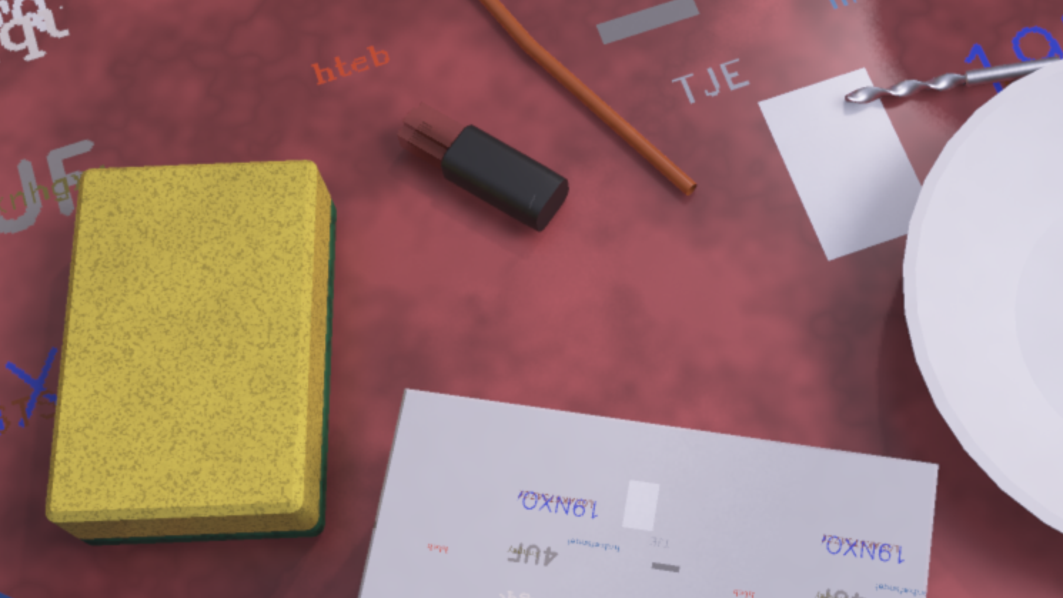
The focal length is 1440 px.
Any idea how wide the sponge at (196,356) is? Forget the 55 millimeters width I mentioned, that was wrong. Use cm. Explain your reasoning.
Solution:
Distance: about 34.9 cm
Edges: (63, 347), (330, 357)
Size in the image = sqrt((330 - 63)^2 + (357 - 347)^2) = 267 px
Physical size = distance * size in the image / focal length = 34.9 * 267 / 1440 = 6.5 cm
